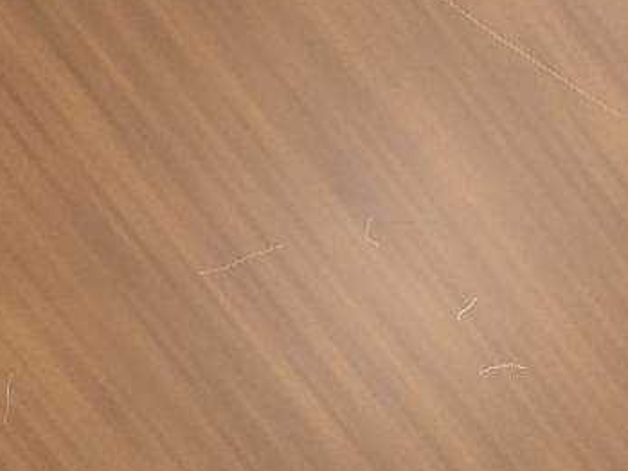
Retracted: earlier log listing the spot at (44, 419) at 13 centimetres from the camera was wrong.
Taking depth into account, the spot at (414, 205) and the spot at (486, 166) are 1.3 centimetres apart.
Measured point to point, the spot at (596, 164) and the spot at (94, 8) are 8.1 centimetres apart.
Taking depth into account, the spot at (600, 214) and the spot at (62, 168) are 8.4 centimetres apart.
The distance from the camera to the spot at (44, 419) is 15.3 centimetres.
